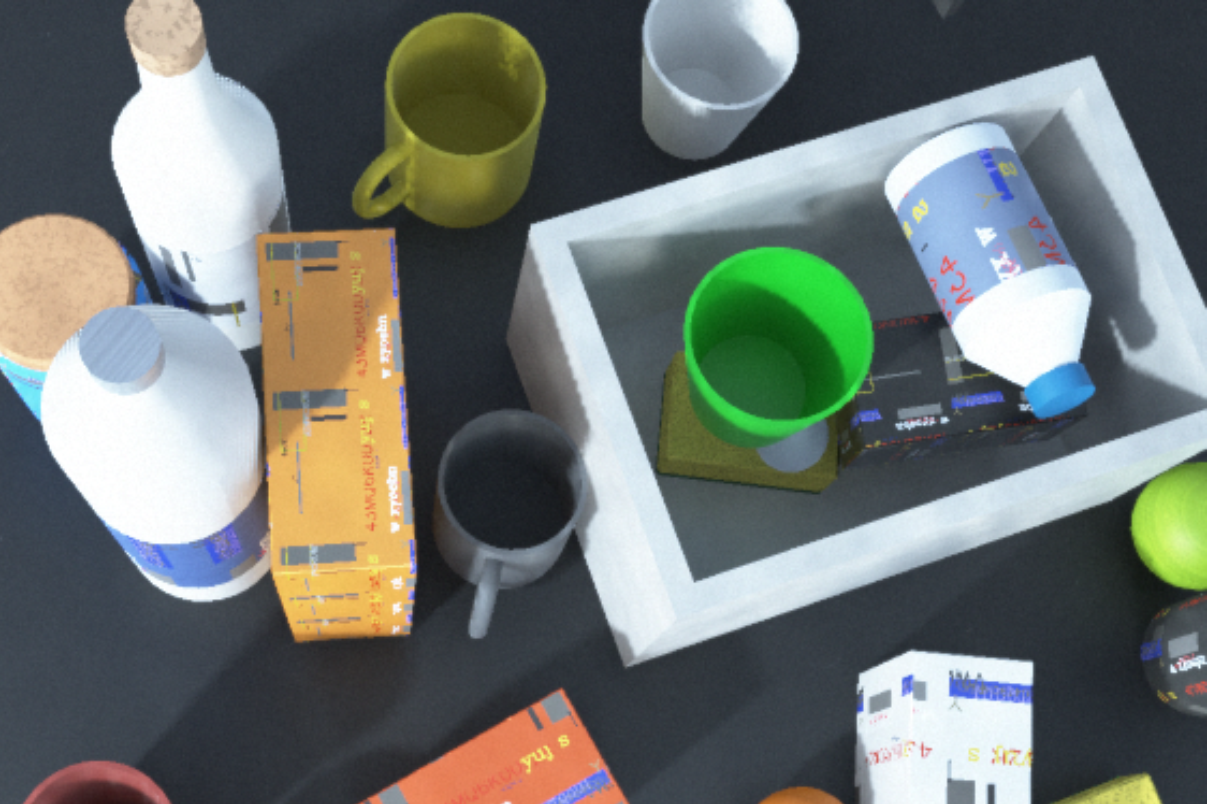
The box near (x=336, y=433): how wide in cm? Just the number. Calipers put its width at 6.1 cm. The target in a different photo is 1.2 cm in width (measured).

6.1

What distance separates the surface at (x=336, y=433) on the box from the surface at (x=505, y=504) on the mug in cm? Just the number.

21.7

